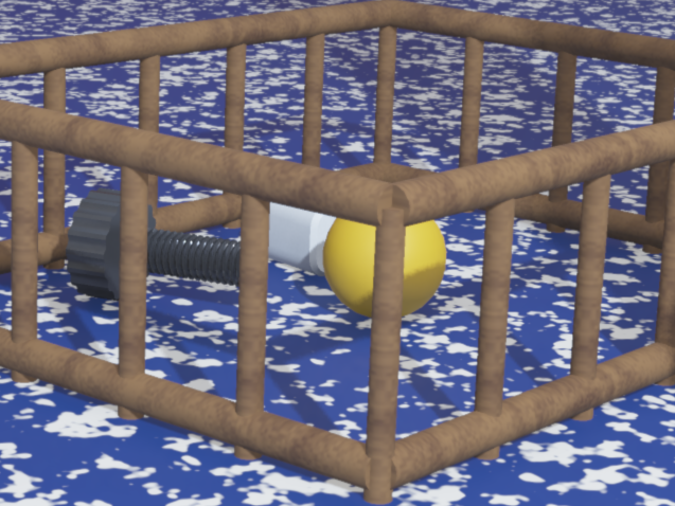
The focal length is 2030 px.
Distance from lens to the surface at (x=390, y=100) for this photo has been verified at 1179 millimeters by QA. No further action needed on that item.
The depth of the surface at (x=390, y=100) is 1179 millimeters.
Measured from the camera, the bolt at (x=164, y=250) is 928 millimeters away.
